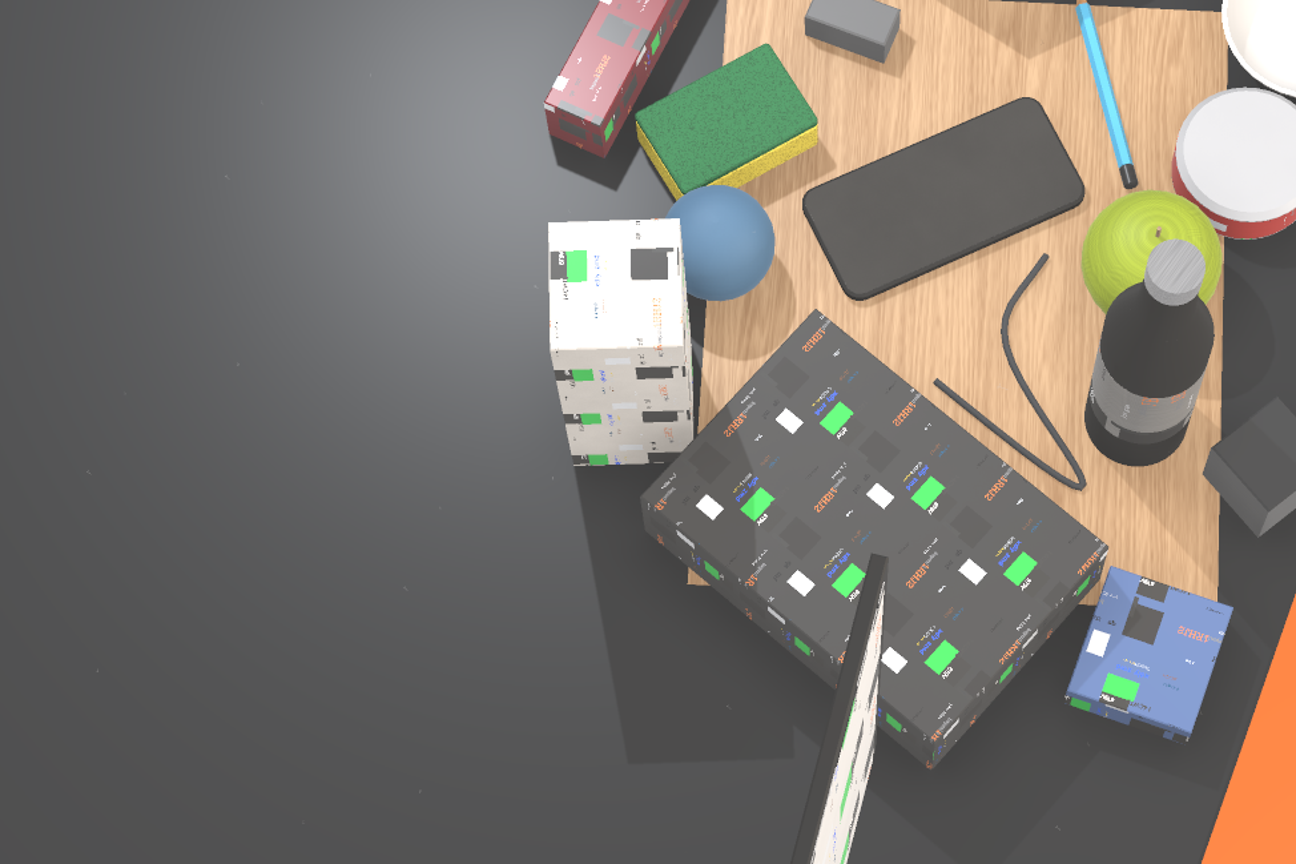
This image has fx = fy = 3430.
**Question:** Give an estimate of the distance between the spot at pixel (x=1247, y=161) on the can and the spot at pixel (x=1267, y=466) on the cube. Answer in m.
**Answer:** about 0.19 metres

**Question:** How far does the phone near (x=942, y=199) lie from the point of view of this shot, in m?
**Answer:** about 2.01 metres

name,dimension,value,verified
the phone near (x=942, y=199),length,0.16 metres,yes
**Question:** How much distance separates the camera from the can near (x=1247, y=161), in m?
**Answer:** about 2.05 metres

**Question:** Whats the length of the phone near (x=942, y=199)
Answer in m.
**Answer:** 0.16 metres

